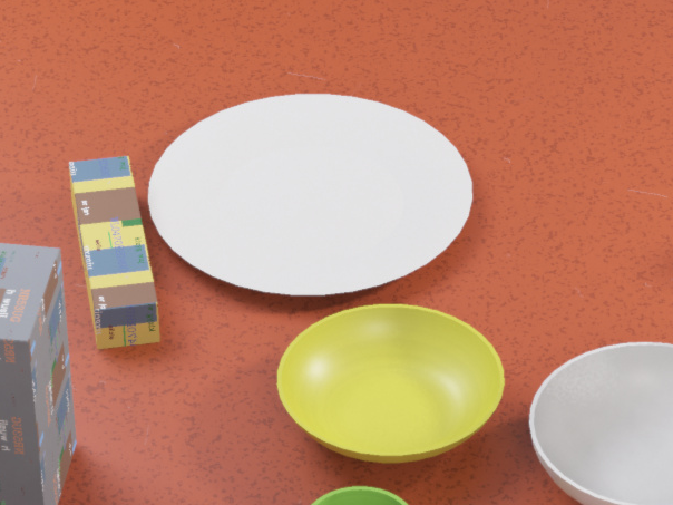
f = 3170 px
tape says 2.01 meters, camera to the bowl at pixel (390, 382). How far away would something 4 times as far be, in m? 8.04 meters
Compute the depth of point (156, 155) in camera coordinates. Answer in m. 2.2 meters
